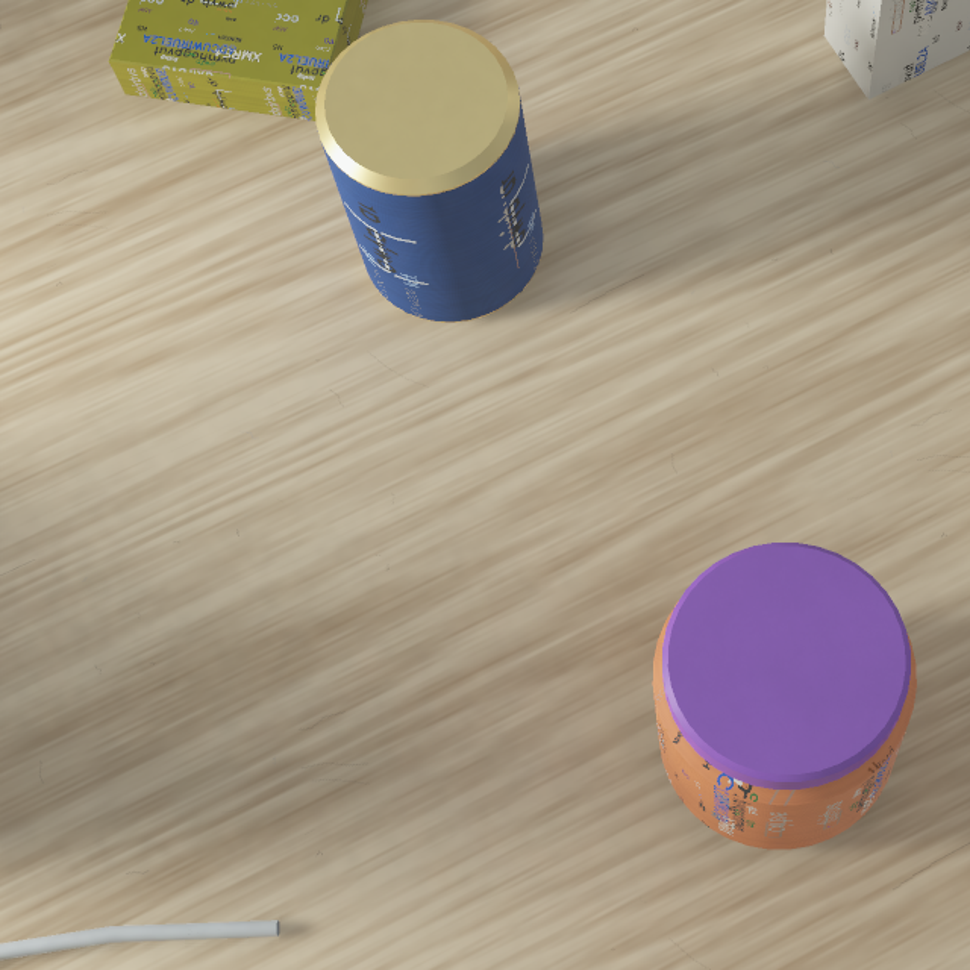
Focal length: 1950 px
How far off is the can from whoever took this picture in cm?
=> 69.1 cm
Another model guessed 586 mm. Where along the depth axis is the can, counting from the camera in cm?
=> 69.1 cm
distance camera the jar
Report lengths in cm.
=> 63.1 cm
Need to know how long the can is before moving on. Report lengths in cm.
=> 12.4 cm
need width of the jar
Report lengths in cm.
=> 8.6 cm
